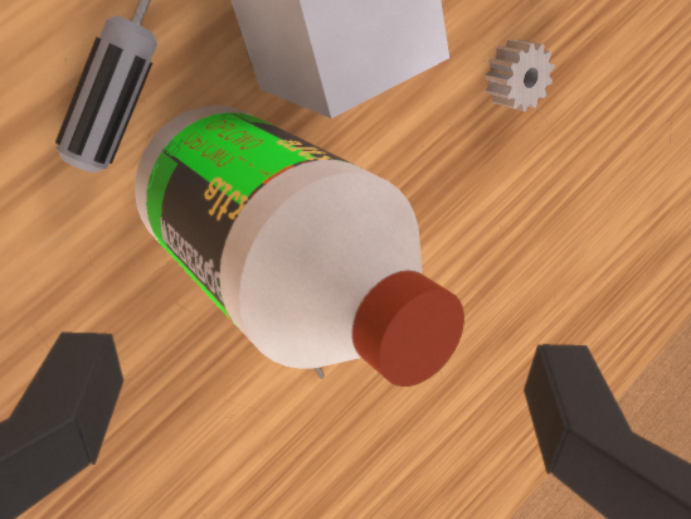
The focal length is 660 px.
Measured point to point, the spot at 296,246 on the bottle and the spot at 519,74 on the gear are 0.21 m apart.
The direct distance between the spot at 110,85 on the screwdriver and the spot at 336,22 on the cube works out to 0.08 m.
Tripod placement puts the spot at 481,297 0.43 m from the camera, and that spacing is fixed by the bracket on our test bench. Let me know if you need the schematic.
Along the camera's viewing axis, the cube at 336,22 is 0.23 m out.
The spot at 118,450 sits 0.32 m from the camera.
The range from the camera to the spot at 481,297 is 0.43 m.
